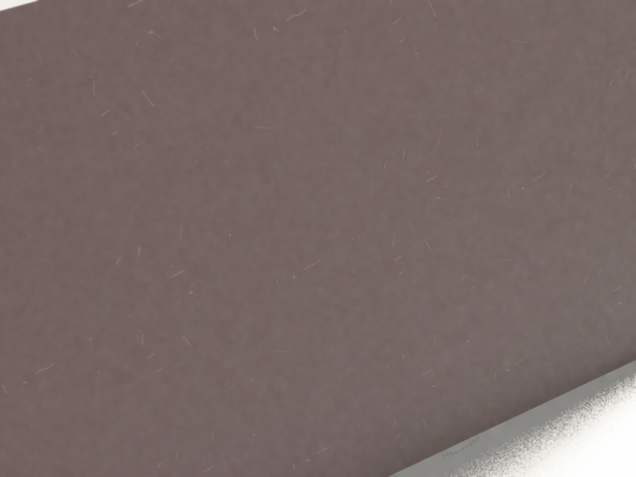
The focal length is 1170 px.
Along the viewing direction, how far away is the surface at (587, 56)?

The depth is 10.9 inches.

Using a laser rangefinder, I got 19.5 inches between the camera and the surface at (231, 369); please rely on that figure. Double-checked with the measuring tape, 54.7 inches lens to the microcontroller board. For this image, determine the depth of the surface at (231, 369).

The answer is 19.5 inches.

